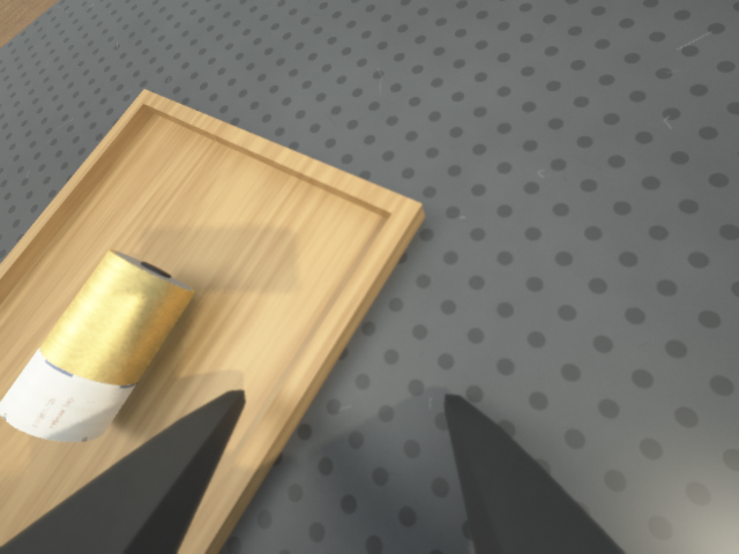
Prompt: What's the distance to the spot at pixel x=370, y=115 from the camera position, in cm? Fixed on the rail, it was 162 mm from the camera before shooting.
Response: 16.2 centimetres

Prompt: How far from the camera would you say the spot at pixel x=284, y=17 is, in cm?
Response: about 20.2 centimetres

